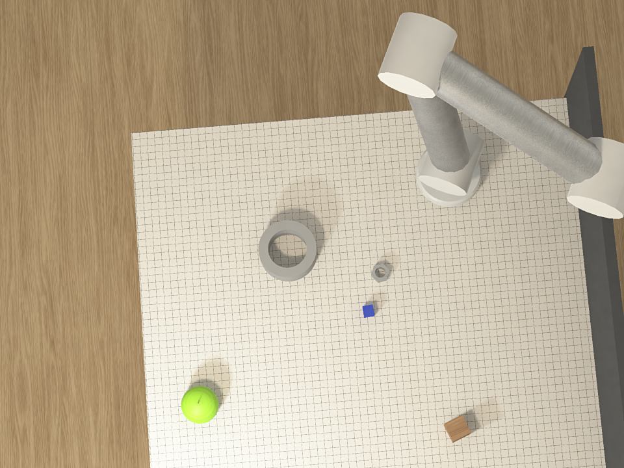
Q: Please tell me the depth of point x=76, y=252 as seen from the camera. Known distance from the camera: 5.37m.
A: It's 5.37m.
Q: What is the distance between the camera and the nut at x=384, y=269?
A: The depth is 4.29m.
